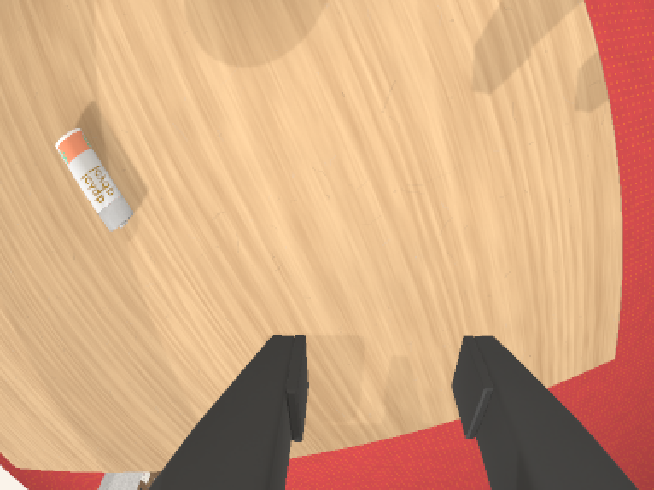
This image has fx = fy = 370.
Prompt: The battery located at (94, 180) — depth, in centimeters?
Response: 14.1 centimeters

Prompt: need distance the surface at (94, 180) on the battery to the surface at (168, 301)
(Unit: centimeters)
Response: 7.3 centimeters

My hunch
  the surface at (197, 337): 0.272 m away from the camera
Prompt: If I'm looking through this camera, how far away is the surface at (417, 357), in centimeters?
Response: 18.6 centimeters

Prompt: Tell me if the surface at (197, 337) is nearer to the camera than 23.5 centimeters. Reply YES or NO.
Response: YES

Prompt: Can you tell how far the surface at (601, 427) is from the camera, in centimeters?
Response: 148 centimeters

